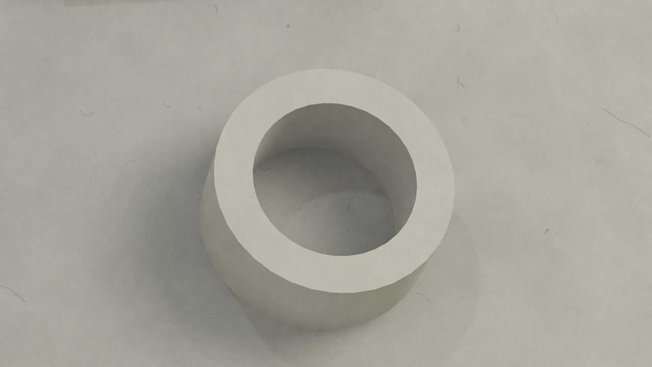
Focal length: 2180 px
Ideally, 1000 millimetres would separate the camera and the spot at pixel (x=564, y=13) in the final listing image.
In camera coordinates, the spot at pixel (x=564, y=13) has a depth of 1104 millimetres.
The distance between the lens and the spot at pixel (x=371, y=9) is 1084 millimetres.
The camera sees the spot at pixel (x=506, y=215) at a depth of 1051 millimetres.
